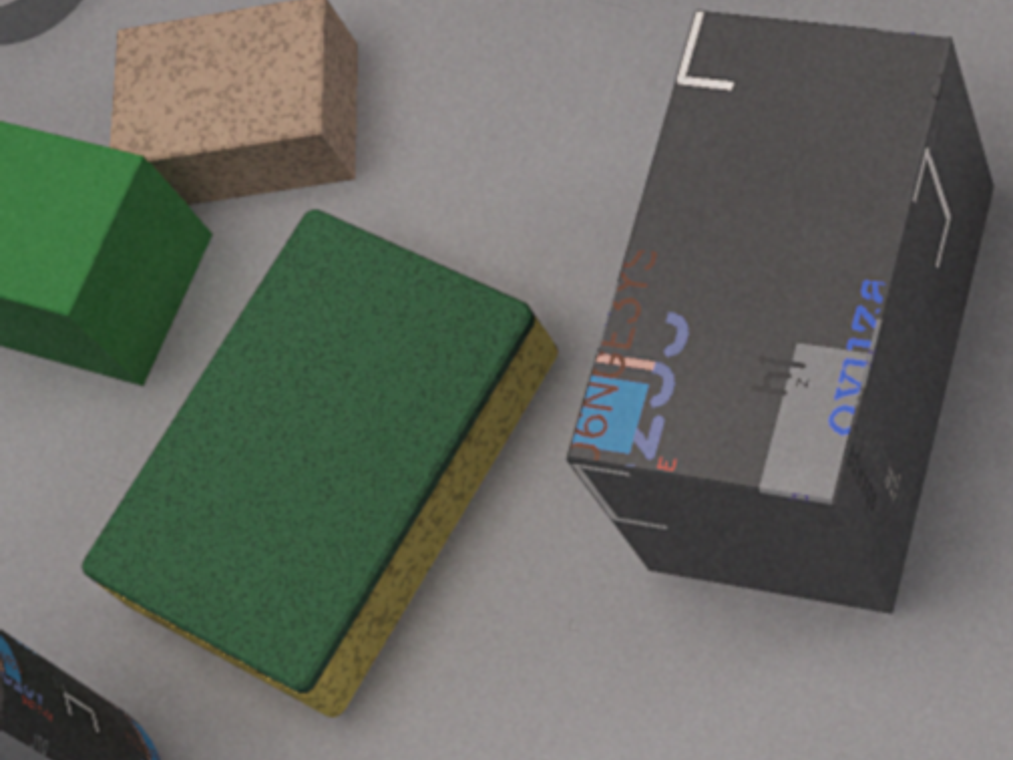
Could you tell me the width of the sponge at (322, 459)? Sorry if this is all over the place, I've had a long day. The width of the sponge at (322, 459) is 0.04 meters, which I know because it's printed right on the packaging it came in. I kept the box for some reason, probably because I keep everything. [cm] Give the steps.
Actual size ~ 4.0 cm (as stated)
So the width is 4.0 cm.
